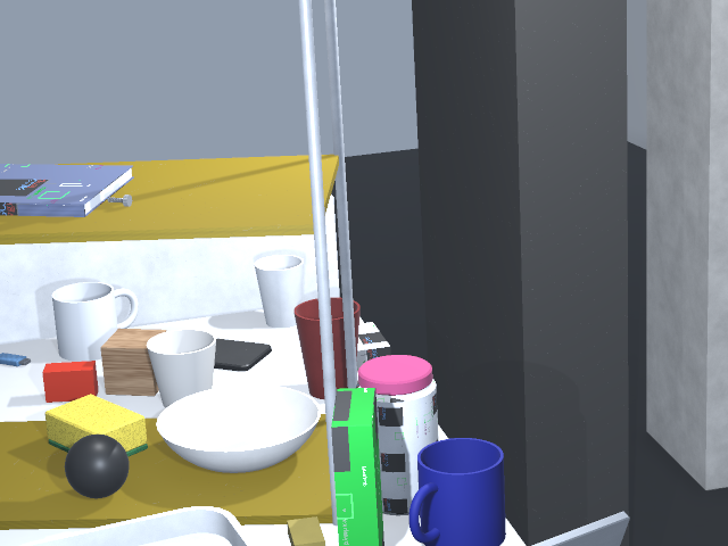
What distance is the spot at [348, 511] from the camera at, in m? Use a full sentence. Along the camera's viewing axis, the spot at [348, 511] is 1.59 meters out.
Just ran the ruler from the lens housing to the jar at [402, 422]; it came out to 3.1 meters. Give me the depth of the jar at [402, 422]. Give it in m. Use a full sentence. The distance from the camera to the jar at [402, 422] is 3.1 meters.
